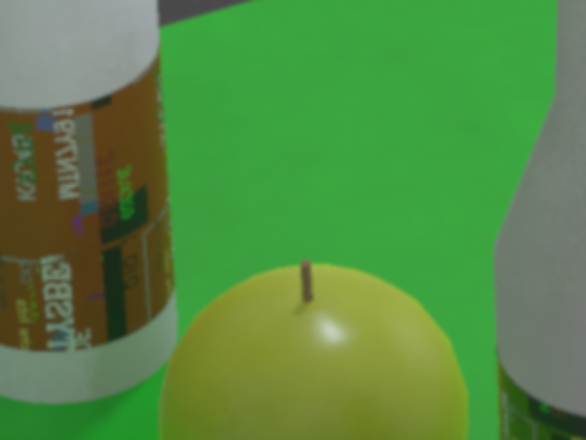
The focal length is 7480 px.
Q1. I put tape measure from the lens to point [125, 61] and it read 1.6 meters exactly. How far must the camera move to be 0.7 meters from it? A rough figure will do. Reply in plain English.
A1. Going by the figure you gave, it's 0.9 meters.

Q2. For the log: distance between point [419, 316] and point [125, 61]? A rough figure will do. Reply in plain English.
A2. I get 0.1 meters.

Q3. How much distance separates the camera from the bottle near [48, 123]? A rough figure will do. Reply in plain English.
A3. It's 1.6 meters away.

